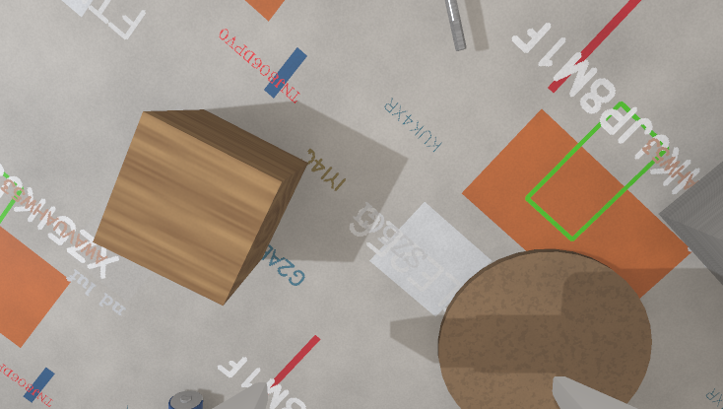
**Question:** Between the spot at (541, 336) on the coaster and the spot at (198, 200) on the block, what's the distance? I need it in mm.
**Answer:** approx. 145mm

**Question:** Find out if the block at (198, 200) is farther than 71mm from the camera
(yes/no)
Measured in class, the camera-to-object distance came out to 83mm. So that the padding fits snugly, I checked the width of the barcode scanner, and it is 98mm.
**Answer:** yes

